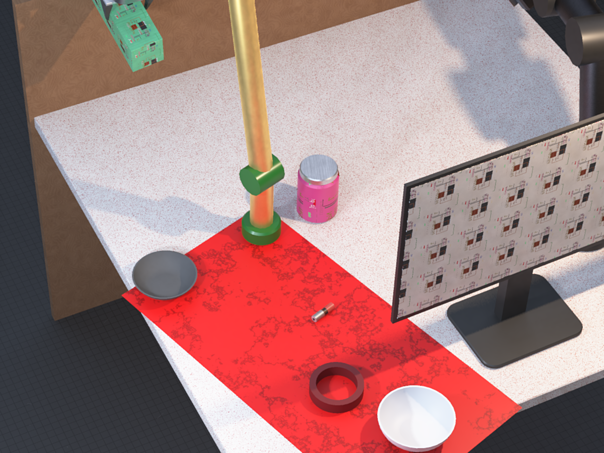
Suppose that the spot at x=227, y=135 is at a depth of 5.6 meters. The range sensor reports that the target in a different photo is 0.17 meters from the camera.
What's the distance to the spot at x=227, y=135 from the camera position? 5.6 meters
